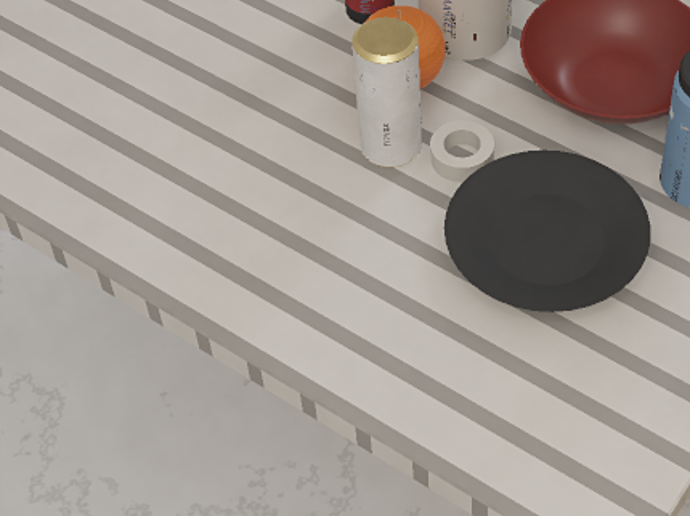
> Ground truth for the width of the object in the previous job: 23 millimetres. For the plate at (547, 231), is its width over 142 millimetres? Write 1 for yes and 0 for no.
1
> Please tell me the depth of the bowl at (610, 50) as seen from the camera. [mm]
1327 millimetres
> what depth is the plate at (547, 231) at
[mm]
1180 millimetres
